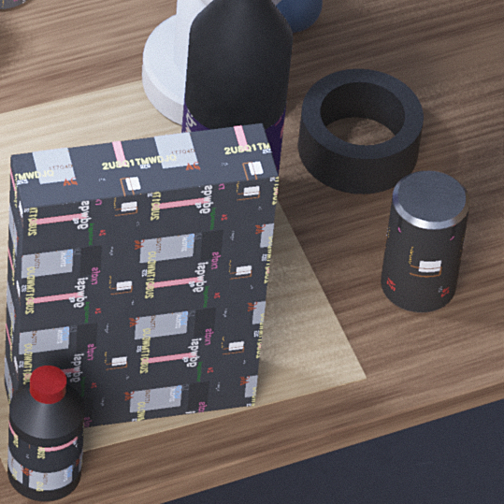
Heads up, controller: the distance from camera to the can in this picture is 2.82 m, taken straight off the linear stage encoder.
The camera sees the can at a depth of 2.82 m.
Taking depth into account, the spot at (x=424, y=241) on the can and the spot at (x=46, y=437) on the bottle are 0.32 m apart.
